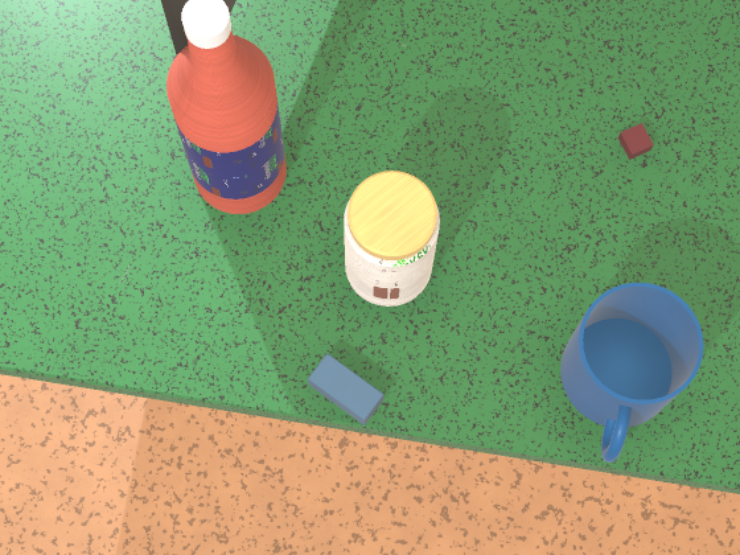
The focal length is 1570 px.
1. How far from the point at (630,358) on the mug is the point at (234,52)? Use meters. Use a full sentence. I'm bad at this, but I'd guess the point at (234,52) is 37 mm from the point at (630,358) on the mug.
The segment joining the point at (630,358) on the mug and the point at (234,52) has a length of 0.417 meters.
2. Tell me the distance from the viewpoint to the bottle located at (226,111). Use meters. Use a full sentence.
The camera depth at the bottle located at (226,111) is 1.072 meters.
